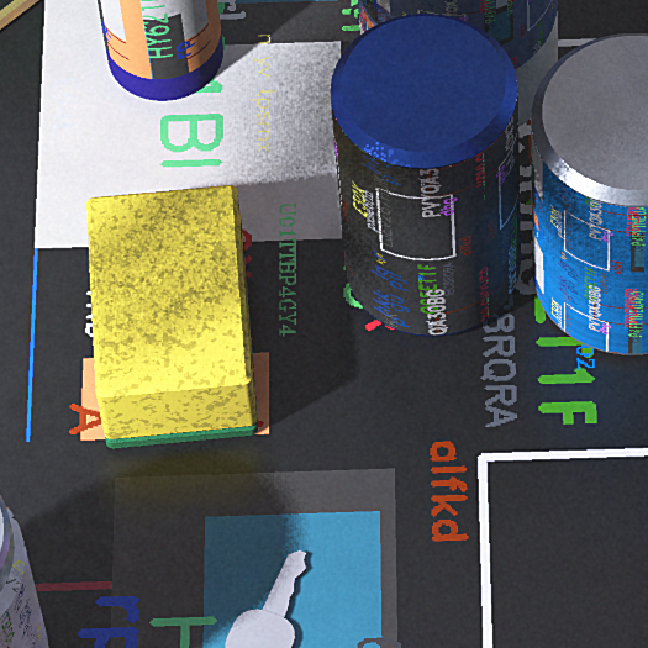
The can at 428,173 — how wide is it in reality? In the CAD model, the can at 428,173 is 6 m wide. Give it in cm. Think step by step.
6 m can't be right, so I'll go by the picture.
Depth ≈ 140.1 cm
Opposite edges: (338, 181), (519, 167)
Size in the image = sqrt((519 - 338)^2 + (181 - 167)^2) = 182 px
Focal length ≈ 3930 px
True size = depth * size in the image / focal length = 140.1 * 182 / 3930 = 6.5 cm
